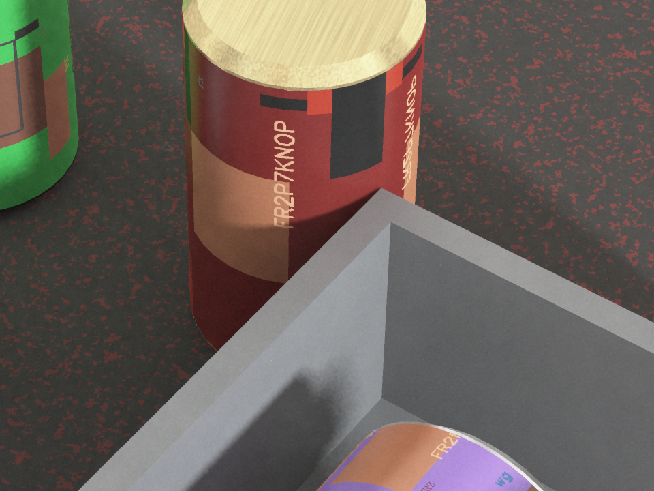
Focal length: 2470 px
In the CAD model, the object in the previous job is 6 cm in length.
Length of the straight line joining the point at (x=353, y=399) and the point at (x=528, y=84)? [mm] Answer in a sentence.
They're about 168 mm apart.
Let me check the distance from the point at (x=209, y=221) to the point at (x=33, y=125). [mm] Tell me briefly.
About 87 mm.
